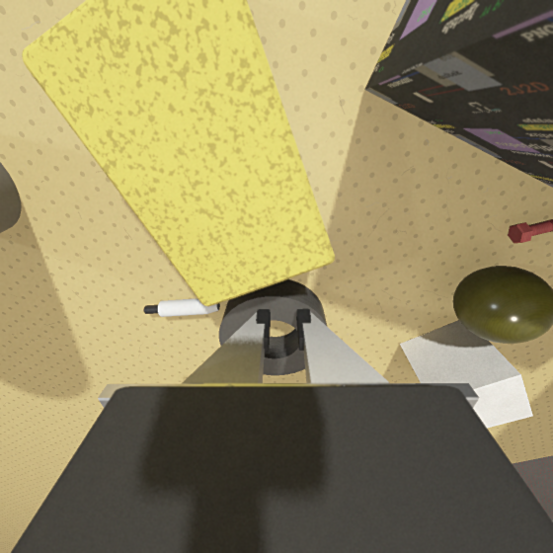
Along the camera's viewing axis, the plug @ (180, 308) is 14.7 centimeters out.
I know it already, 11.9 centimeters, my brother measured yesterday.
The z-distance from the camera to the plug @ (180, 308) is 11.9 centimeters.
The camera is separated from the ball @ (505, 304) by 9 centimeters.
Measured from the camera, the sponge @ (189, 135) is 5.9 centimeters away.
